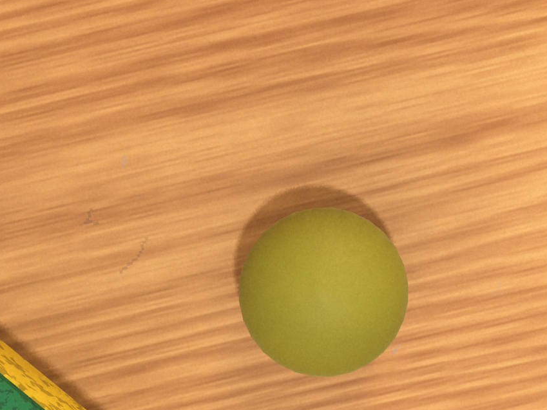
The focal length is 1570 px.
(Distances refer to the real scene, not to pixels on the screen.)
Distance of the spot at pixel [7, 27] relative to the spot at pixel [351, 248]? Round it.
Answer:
0.11 m
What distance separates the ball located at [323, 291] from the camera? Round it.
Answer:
0.35 m
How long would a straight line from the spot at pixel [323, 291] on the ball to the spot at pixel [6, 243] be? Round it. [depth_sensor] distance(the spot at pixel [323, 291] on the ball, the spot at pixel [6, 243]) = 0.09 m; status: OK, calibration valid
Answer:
0.09 m
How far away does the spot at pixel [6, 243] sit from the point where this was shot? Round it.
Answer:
0.4 m
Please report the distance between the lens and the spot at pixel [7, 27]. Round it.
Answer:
0.4 m
